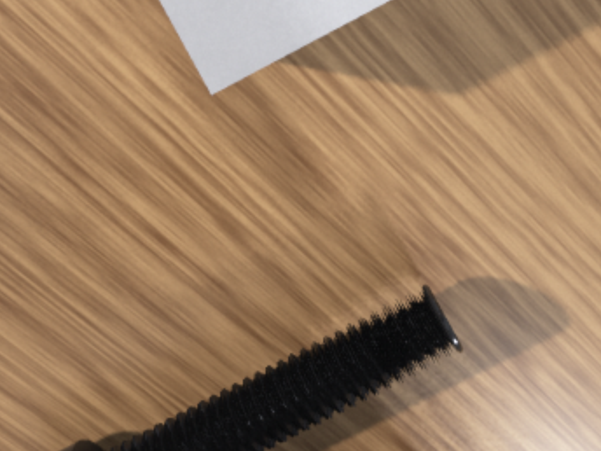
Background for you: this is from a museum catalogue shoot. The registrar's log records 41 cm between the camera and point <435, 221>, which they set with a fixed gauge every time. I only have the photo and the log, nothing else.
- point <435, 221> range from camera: 41 cm.
